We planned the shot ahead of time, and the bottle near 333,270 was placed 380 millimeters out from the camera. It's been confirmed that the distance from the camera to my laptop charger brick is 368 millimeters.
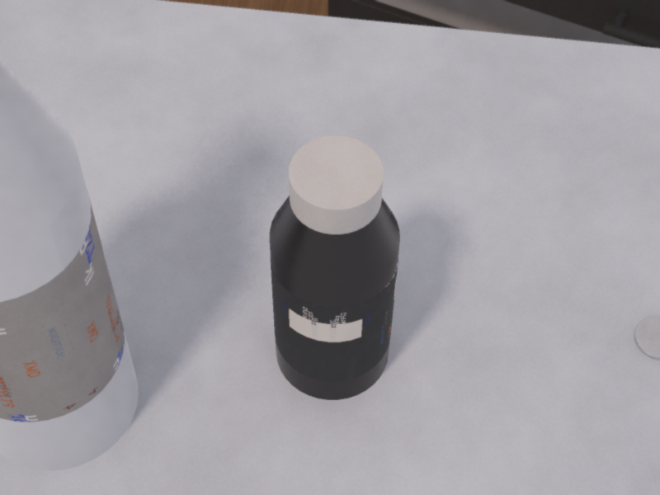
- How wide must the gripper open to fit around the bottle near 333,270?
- 43 millimeters
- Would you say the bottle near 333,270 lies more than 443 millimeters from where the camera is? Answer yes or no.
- no
